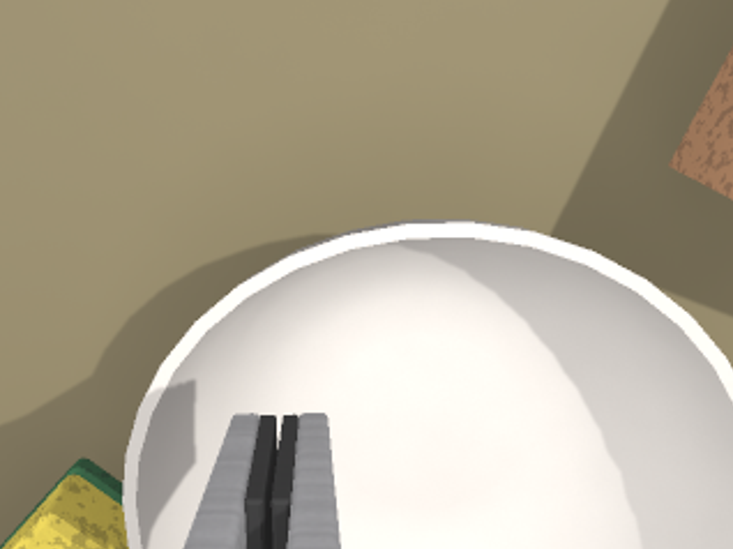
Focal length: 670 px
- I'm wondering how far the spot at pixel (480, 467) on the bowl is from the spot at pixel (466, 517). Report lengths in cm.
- 1.7 cm.
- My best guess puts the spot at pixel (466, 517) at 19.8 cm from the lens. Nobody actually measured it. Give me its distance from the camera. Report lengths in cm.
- 20.2 cm.
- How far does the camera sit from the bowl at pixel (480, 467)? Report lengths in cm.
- 19.6 cm.
